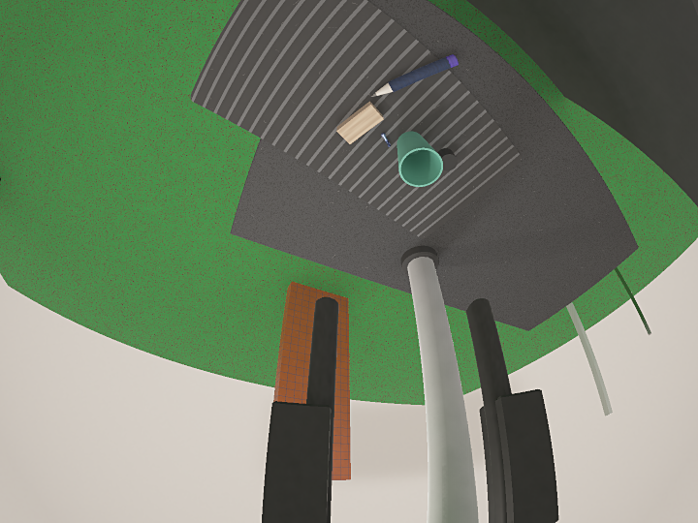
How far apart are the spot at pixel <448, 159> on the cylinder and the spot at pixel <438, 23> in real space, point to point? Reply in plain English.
Estimated: 227 millimetres.
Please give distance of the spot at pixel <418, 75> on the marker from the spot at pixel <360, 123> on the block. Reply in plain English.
About 117 millimetres apart.
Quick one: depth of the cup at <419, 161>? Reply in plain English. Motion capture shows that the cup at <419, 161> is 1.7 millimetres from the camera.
Roughly 444 millimetres. The 1.7 millimetres figure must have the wrong number or unit.
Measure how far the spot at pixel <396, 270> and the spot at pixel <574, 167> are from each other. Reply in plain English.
approx 493 millimetres
